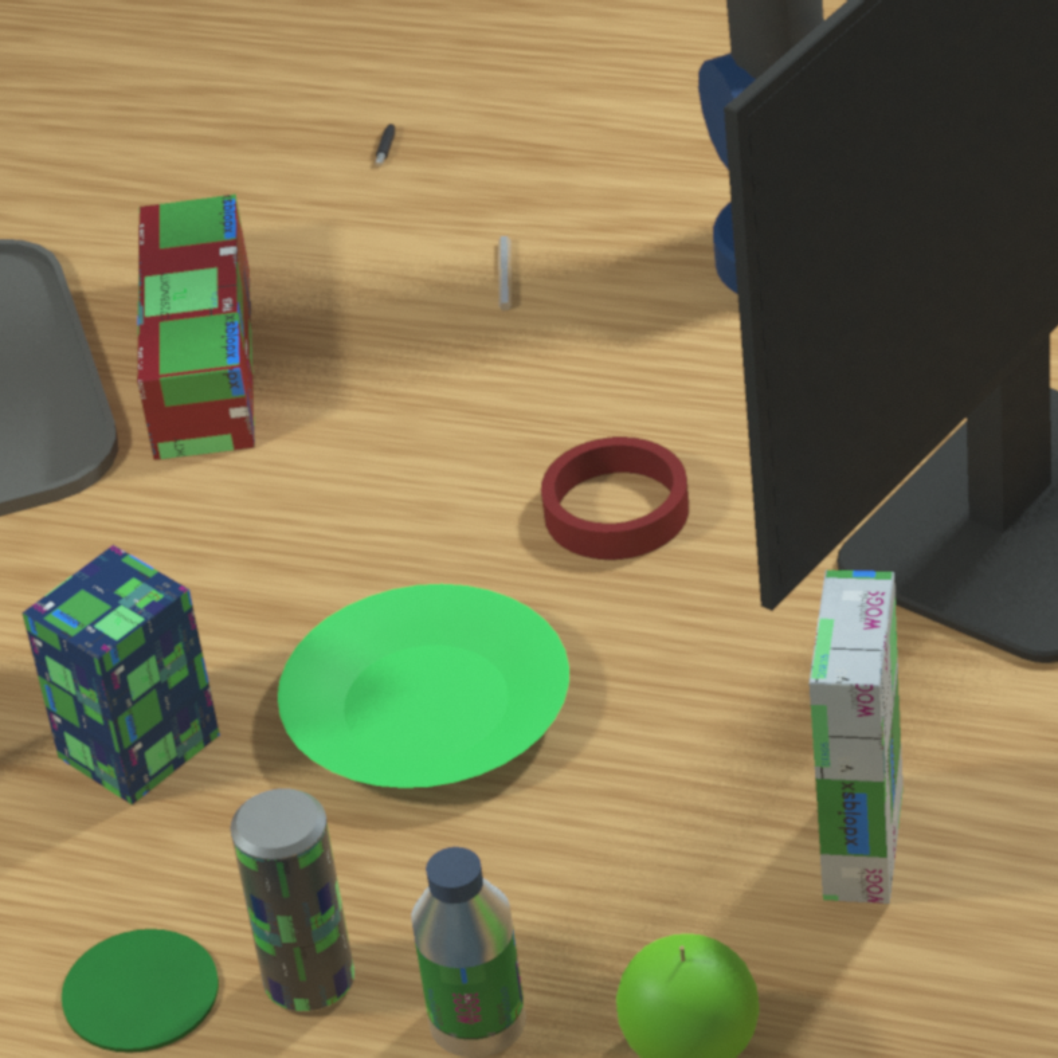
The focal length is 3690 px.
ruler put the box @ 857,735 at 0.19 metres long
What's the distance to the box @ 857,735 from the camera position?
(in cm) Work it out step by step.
Real size = 19.0 cm (given)
Opposite edges: (849, 571), (863, 901)
Size in the image = sqrt((863 - 849)**2 + (901 - 571)**2) = 330 px
Distance = focal length * real size / size in the image = 3690 * 19.0 / 330 = 212.5 cm
